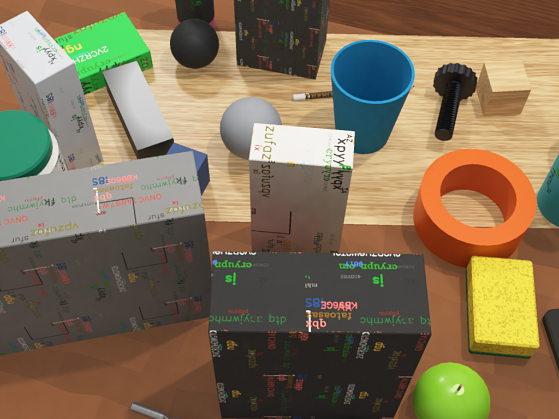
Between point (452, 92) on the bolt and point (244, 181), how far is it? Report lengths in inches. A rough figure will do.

about 10 inches

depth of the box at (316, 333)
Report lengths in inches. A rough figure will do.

about 22 inches

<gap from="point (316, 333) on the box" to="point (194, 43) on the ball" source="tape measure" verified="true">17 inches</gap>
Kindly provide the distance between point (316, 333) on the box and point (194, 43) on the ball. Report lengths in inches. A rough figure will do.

17 inches

